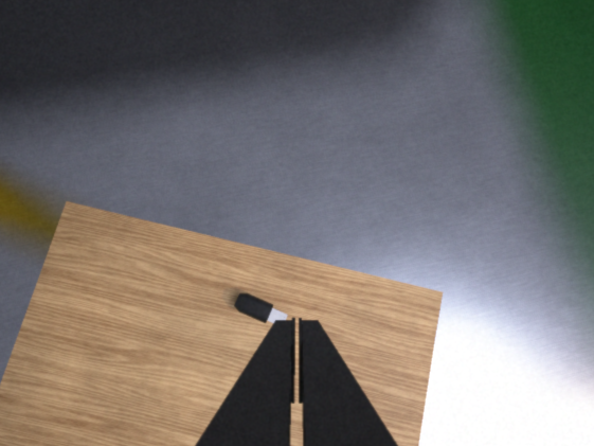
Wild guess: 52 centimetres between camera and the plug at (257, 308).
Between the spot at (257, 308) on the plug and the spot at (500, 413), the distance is 24 centimetres.
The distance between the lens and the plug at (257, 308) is 39 centimetres.
